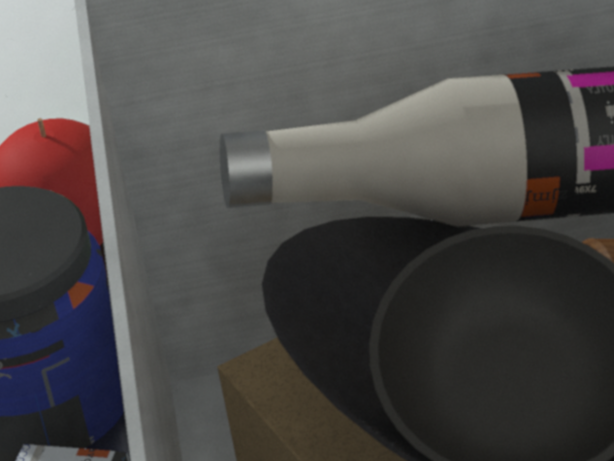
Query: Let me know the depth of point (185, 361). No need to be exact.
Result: 41 inches.
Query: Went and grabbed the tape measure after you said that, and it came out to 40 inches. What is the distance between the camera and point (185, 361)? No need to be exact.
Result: Based on your figure, 40 inches.
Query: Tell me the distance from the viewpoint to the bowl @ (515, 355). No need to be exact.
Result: 31 inches from the camera.
